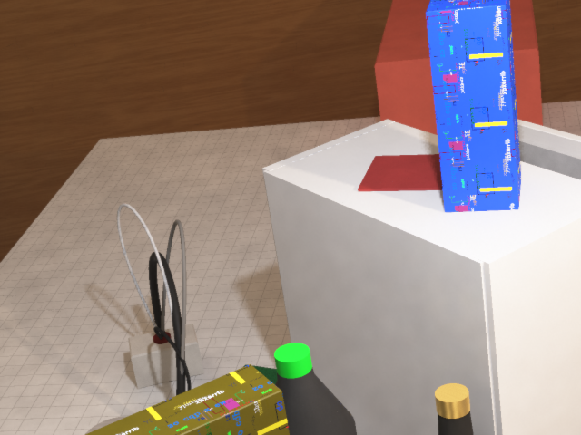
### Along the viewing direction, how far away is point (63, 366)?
161.8 centimeters.

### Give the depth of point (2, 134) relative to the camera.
343.9 centimeters.

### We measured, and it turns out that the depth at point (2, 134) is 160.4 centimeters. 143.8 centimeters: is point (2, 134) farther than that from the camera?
Yes.

